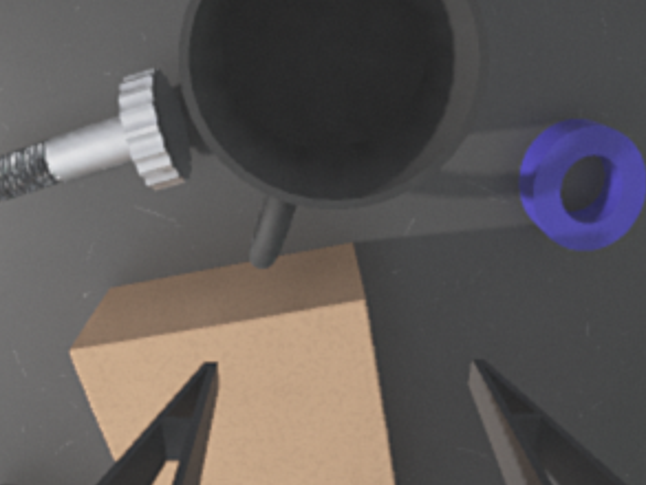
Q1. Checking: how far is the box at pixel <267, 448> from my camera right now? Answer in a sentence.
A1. I'd say 25 cm.

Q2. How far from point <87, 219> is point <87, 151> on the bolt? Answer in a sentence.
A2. They're about 5.4 cm apart.

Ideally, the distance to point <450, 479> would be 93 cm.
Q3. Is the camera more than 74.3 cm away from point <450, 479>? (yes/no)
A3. No

